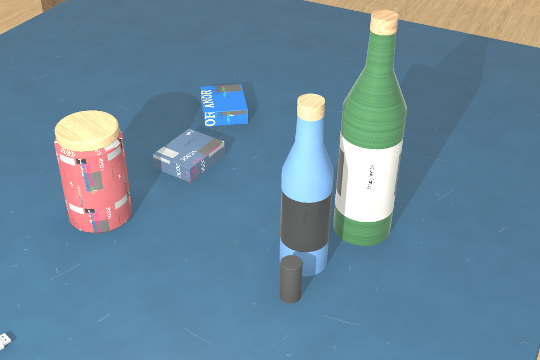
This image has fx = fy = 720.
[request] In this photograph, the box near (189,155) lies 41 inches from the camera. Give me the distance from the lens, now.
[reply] 41 inches
